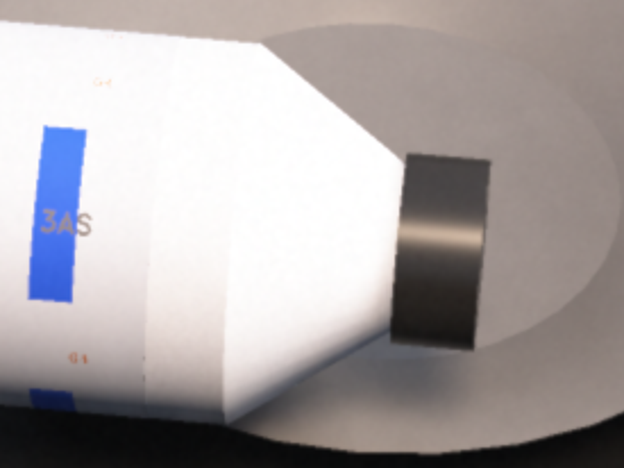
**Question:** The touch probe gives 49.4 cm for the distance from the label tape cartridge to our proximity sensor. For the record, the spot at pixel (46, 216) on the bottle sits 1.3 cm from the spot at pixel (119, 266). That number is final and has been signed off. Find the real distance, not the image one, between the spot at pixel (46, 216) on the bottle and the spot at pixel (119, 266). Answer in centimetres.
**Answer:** Straight line: 1.3 cm.

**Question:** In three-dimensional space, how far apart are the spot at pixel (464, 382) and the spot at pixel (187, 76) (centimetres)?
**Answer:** I get 7.8 cm.

